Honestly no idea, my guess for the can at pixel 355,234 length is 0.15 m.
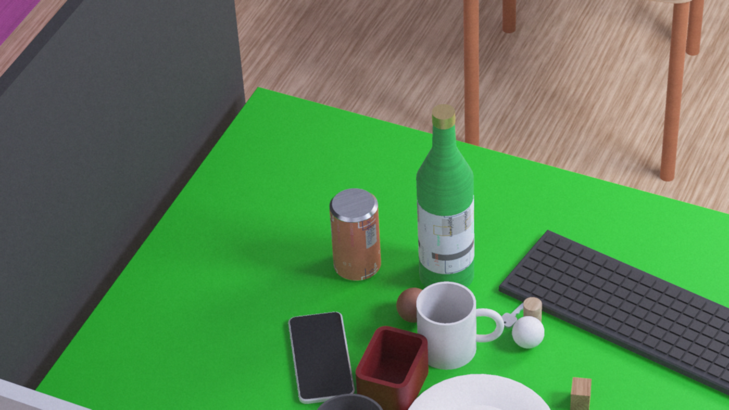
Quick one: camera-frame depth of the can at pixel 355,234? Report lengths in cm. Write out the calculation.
Physical size ~ 13.3 cm
Edges: (352, 188), (358, 280)
Size in the image = sqrt((358 - 352)**2 + (280 - 188)**2) = 92 px
Focal length ~ 2050 px
Distance from the camera = focal length * physical size / size in the image = 2050 * 13.3 / 92 = 296.4 cm
